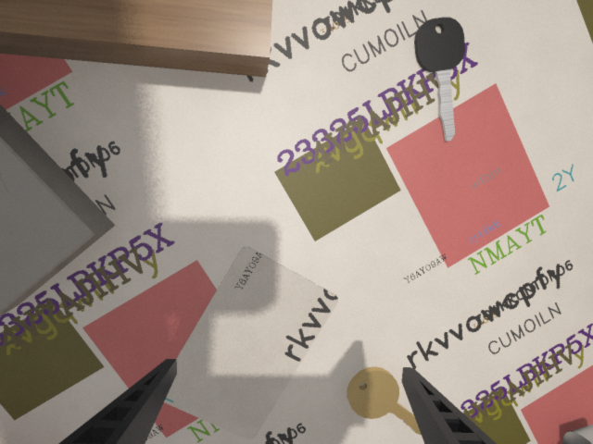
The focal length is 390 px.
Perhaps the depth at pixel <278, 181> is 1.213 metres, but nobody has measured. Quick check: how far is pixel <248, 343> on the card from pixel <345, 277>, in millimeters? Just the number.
56

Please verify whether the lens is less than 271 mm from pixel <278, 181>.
Yes.

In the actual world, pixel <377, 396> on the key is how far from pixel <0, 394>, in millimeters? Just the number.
178

